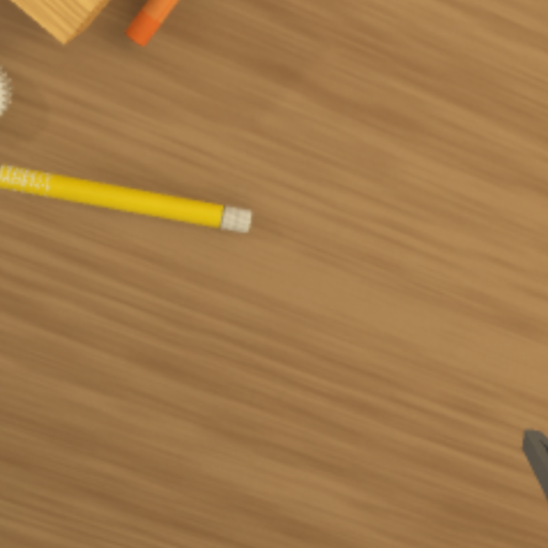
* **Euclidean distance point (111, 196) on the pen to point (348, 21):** 13.4 centimetres
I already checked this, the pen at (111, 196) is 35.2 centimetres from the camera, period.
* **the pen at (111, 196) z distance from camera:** 35.2 centimetres
